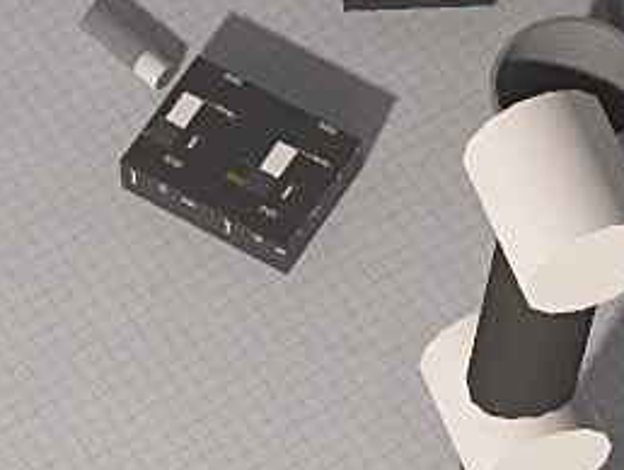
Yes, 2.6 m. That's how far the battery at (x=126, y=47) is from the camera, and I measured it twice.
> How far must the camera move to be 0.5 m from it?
That comes to 2.1 m.
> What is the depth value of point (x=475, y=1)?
Point (x=475, y=1) sits 2.62 m from the camera.
